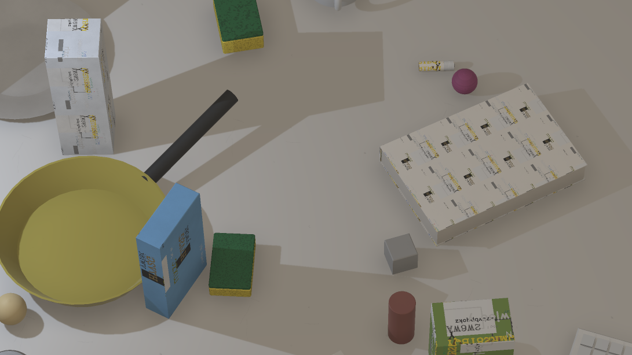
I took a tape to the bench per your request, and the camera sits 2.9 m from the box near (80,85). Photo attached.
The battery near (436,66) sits 3.09 m from the camera.
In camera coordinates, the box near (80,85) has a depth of 2.9 m.
